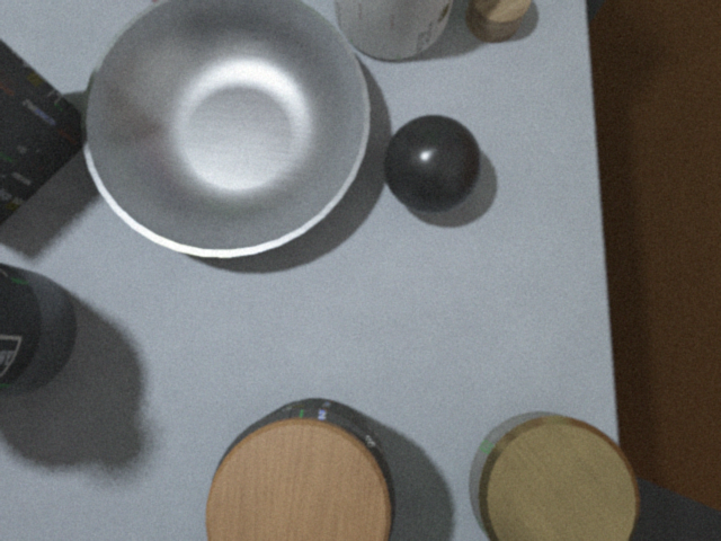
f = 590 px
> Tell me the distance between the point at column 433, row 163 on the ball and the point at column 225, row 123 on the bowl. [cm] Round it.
approximately 14 cm
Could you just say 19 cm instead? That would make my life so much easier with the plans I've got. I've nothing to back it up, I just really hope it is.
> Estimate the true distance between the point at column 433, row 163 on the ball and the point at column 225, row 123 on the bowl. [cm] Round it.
approximately 14 cm
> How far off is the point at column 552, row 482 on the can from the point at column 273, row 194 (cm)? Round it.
approximately 23 cm
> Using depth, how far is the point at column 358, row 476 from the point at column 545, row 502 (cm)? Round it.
approximately 12 cm
